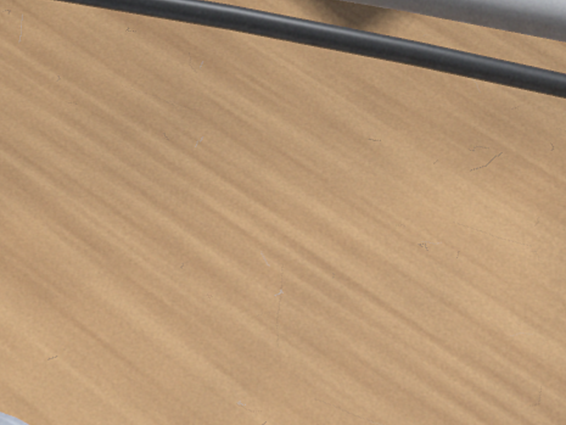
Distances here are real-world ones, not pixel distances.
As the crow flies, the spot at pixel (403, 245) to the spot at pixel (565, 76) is 0.158 m.
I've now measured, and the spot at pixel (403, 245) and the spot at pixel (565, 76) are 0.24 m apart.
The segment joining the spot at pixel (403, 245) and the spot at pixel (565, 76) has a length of 0.24 m.
